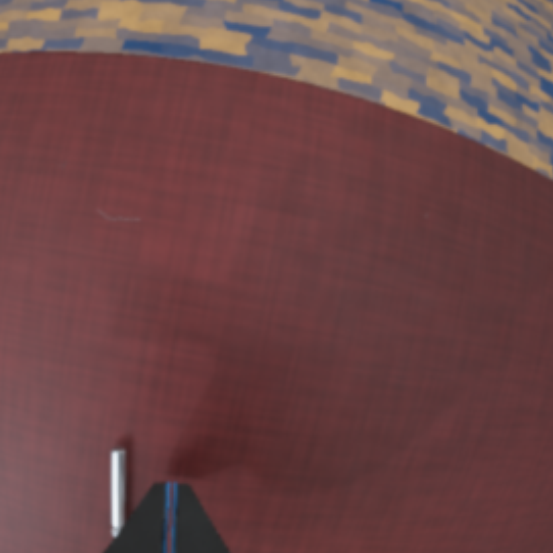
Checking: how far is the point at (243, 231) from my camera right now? Approx. 10.8 centimetres
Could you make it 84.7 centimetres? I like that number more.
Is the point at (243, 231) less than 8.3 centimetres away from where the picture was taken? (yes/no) No
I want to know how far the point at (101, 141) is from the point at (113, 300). Approx. 4.6 centimetres
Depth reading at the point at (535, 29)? Approx. 94.4 centimetres
